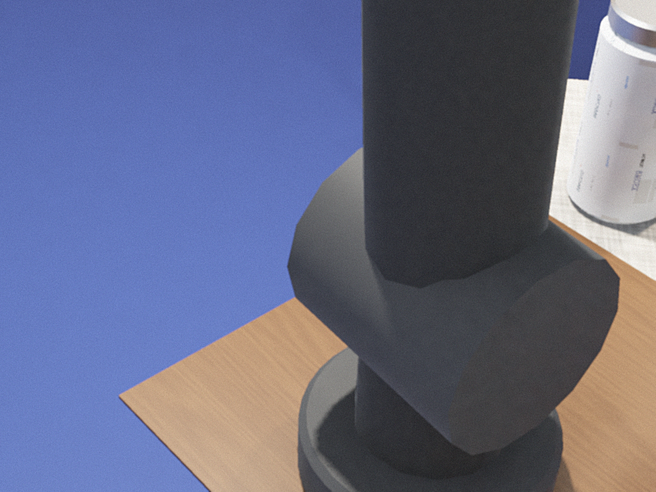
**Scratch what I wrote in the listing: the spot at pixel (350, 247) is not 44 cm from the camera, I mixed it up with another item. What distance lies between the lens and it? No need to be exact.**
The z-distance from the camera to the spot at pixel (350, 247) is 48 cm.

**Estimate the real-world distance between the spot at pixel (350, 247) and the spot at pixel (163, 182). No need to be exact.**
A straight line from the spot at pixel (350, 247) to the spot at pixel (163, 182) would be 134 cm long.

